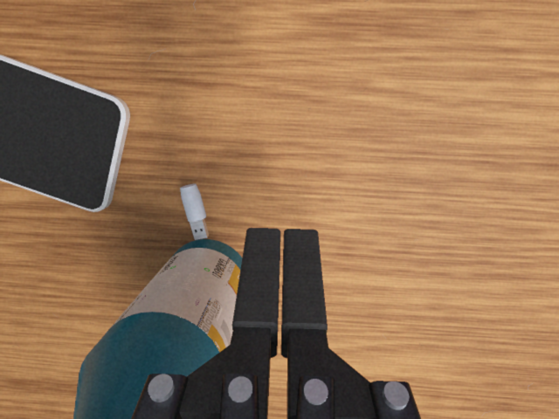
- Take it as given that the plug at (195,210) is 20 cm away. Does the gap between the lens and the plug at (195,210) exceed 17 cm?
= yes
